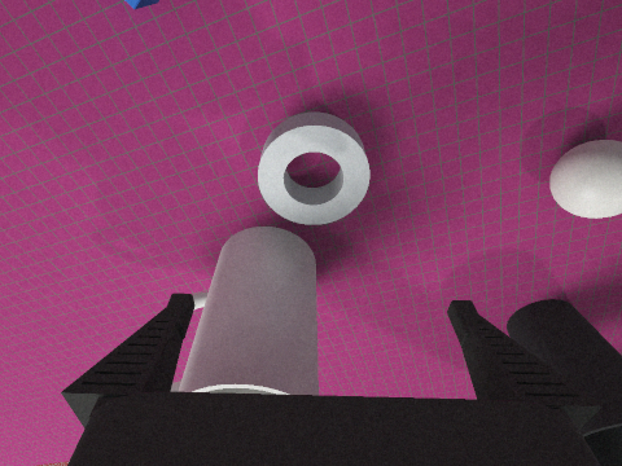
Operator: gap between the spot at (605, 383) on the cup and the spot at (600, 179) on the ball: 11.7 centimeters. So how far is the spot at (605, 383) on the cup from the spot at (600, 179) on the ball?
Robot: 11.7 centimeters
